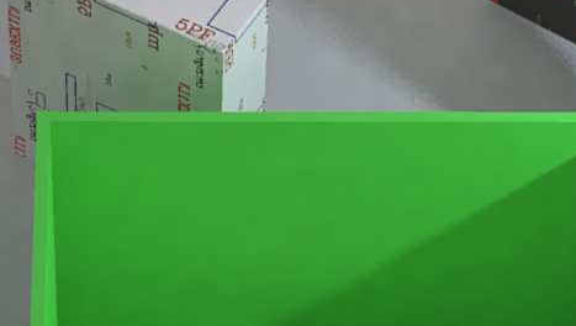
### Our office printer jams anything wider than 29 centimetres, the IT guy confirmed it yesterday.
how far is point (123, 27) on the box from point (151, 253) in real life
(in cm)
15

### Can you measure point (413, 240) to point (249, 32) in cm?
17

